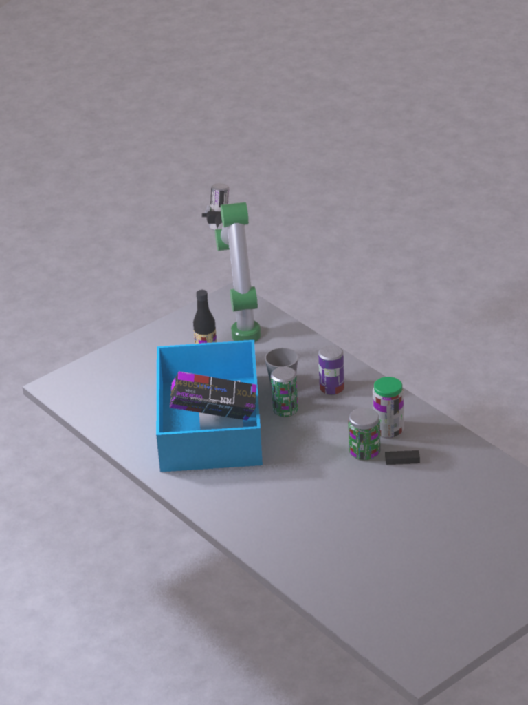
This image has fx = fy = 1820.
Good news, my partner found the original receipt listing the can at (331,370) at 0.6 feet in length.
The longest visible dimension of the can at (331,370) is 0.6 feet.
